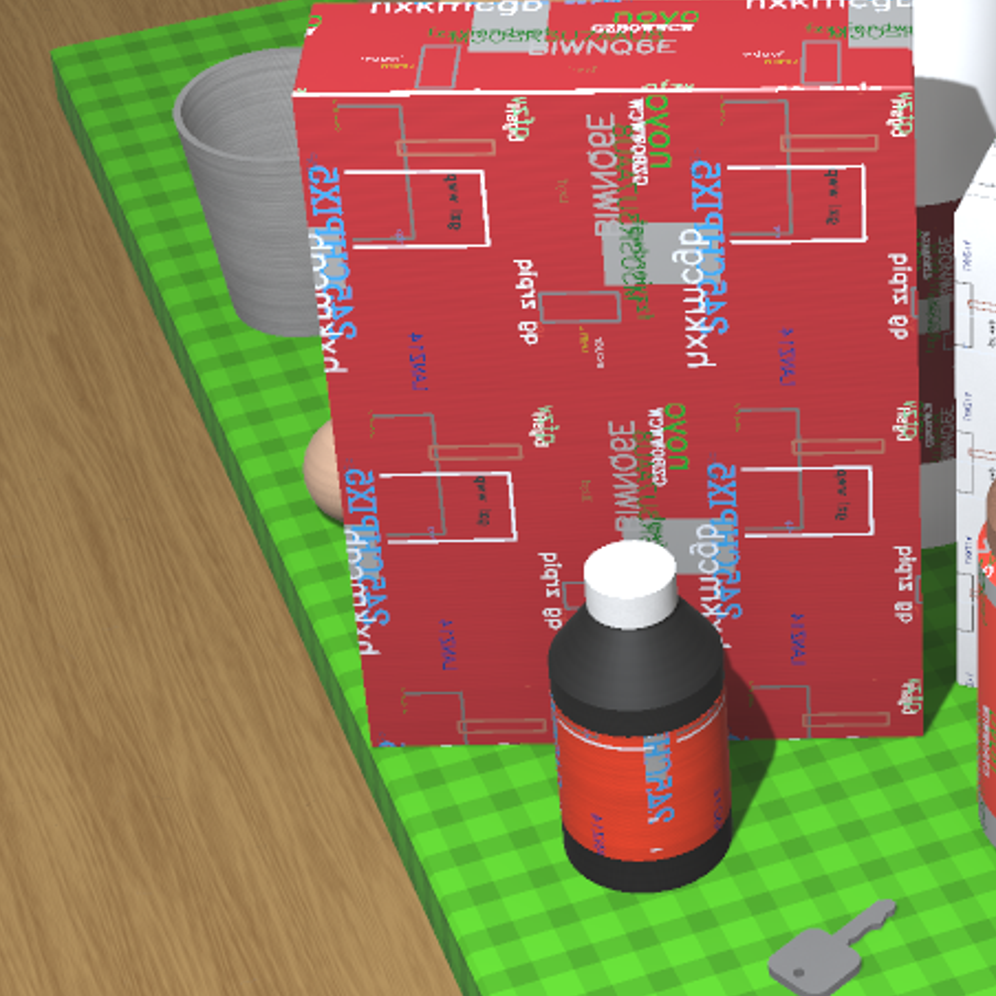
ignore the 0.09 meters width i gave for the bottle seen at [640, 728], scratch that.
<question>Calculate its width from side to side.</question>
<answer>0.06 meters</answer>
